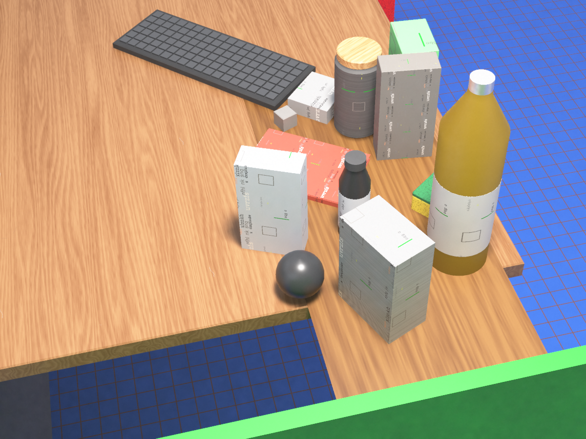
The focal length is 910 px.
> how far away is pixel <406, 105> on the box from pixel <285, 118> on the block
It's about 21.5cm.
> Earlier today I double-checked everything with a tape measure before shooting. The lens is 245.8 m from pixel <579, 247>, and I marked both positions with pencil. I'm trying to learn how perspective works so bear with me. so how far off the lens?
It looks closer to 245.8cm, so I'd double-check that 245.8 m.
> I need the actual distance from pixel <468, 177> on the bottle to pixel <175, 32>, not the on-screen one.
That's roughly 75.4cm.
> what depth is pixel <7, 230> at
The depth is 135.9cm.
